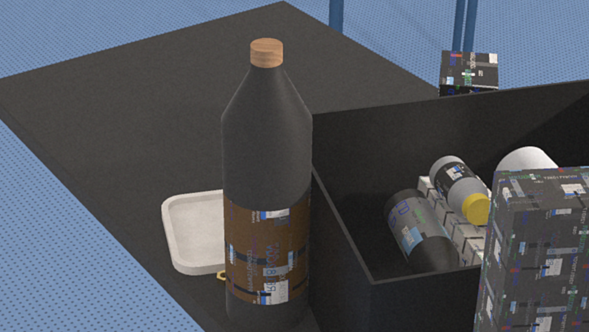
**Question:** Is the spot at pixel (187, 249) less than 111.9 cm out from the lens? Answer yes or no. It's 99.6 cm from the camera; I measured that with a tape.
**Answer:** Yes.

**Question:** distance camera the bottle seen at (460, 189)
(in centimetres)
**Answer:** 88.2 cm from the camera.

